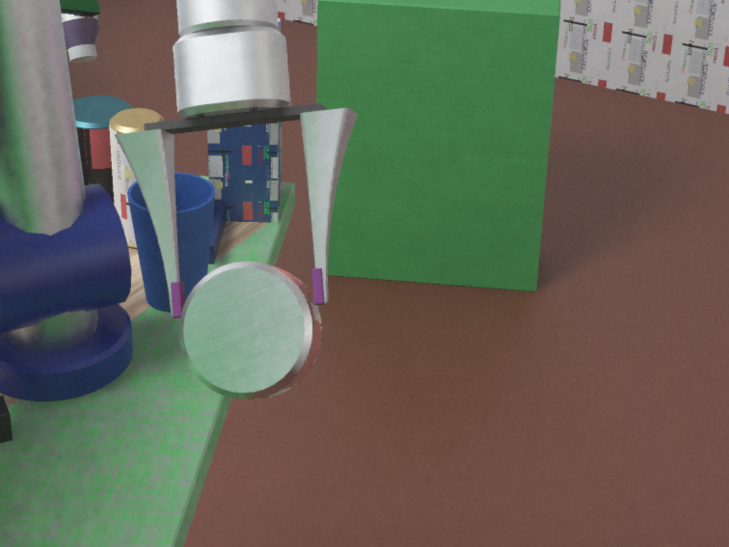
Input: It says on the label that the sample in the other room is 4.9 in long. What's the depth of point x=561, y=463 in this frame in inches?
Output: 114.2
